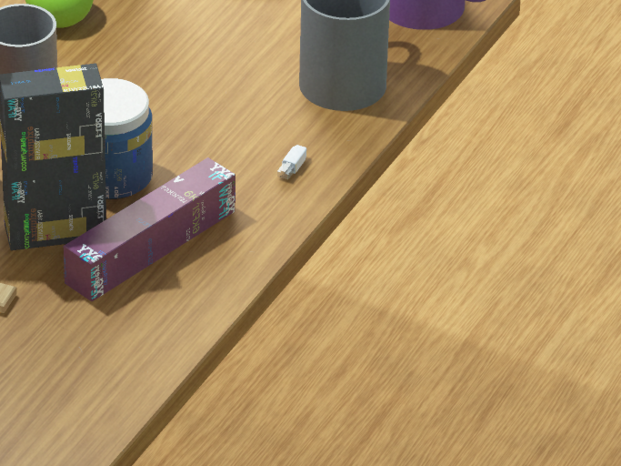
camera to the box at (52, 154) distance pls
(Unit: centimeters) 306
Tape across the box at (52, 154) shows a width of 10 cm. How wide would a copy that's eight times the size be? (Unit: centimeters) 80
